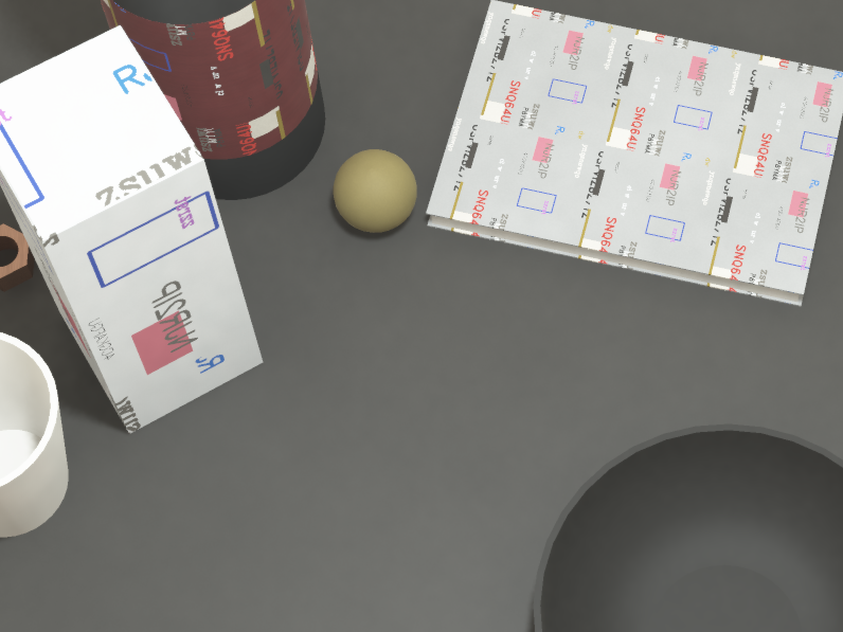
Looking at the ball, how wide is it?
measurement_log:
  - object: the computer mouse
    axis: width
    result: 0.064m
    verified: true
around 0.039m
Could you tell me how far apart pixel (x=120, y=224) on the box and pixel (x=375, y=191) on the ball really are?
around 0.188m
